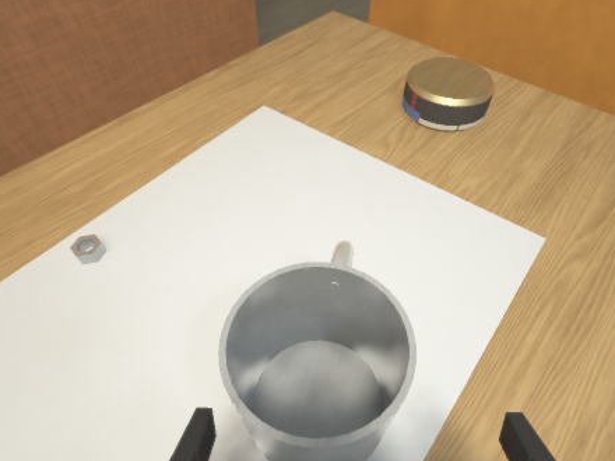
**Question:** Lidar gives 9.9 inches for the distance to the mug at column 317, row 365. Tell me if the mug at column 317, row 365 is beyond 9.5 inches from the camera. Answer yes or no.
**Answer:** yes

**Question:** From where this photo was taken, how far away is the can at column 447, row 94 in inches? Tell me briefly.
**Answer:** The can at column 447, row 94 sits 15.6 inches from the camera.

